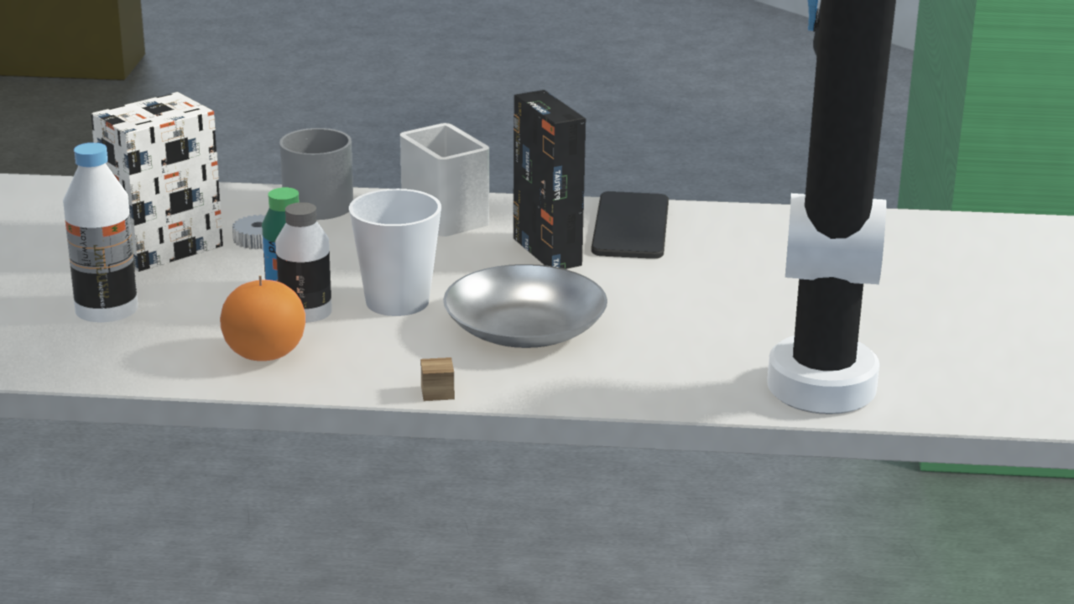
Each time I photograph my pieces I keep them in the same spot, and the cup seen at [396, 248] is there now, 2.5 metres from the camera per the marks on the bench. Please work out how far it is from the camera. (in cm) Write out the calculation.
Depth = 250.0 cm (as stated)
There's nothing to calculate: the depth is 250.0 cm.
